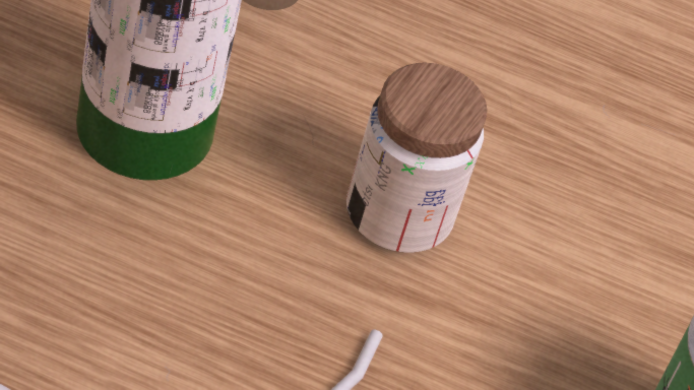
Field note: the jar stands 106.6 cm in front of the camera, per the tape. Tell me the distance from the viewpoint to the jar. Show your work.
Depth = 106.6 cm, as given
No estimate is needed, so the answer is 106.6 cm.
